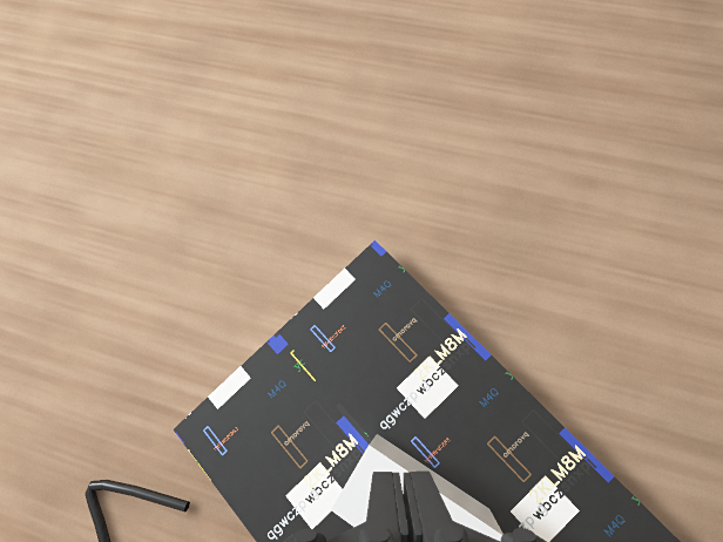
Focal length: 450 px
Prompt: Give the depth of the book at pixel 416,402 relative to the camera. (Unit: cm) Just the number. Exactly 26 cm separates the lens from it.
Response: 26

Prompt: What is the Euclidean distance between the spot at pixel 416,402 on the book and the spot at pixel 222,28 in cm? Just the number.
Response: 31.9

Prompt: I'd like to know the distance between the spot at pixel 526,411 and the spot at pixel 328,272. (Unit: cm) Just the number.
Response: 14.8

